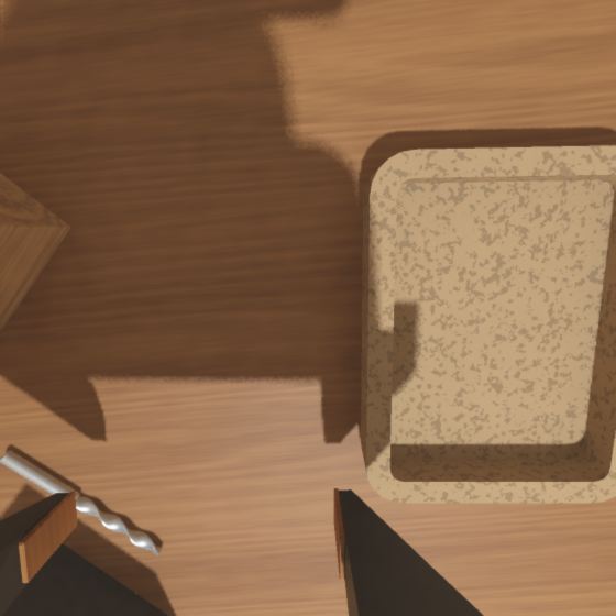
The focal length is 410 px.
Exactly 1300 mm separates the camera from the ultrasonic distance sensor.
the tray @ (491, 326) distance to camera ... 121 mm
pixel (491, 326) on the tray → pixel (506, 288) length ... 12 mm
